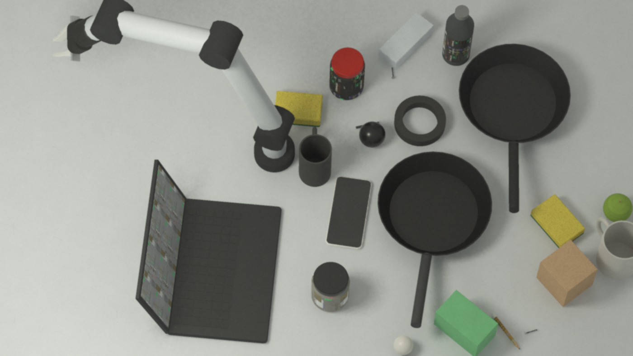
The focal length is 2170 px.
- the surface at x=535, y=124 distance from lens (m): 4.67
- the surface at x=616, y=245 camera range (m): 4.55
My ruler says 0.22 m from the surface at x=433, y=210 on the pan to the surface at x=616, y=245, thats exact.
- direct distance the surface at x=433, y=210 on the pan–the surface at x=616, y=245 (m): 0.22
